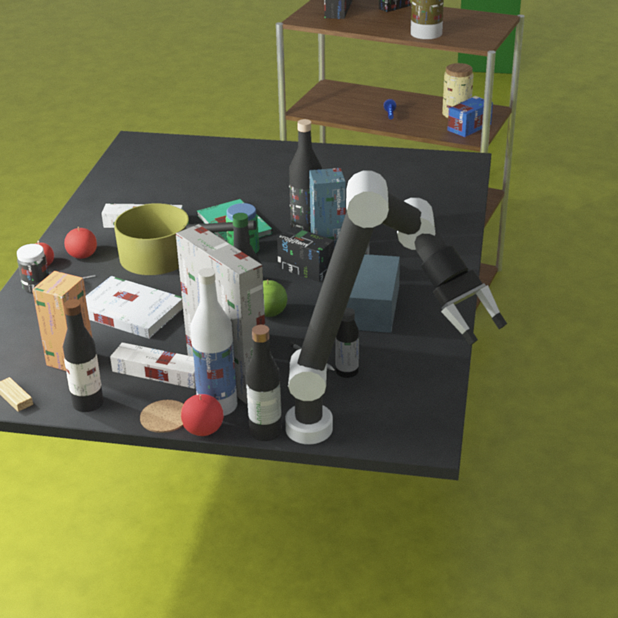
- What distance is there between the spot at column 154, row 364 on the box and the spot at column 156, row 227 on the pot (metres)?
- 0.56 m
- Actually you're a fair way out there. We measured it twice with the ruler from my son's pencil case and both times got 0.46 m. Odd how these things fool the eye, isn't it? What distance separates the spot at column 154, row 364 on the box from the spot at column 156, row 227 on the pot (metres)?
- 0.46 m
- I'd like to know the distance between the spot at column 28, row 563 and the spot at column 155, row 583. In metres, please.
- 0.26 m
